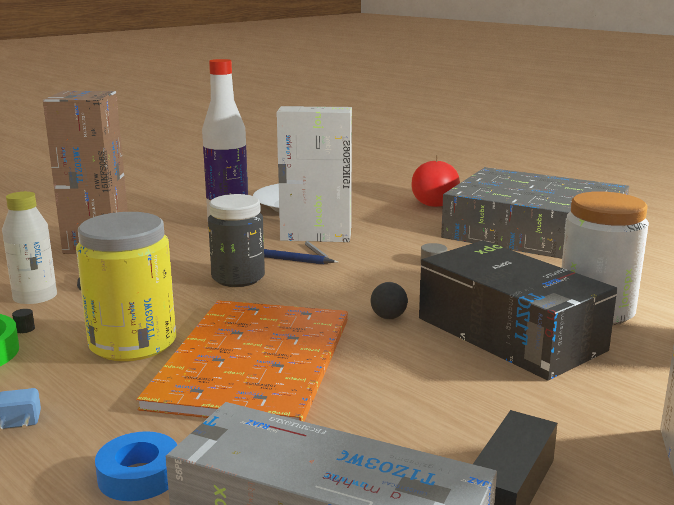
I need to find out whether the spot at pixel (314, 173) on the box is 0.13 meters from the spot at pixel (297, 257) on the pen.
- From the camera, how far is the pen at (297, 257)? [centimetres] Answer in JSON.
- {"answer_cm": 102.1}
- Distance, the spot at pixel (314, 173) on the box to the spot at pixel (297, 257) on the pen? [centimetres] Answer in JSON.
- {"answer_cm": 11.9}
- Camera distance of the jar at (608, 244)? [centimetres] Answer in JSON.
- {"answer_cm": 81.4}
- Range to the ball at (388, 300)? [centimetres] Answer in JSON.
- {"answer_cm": 84.4}
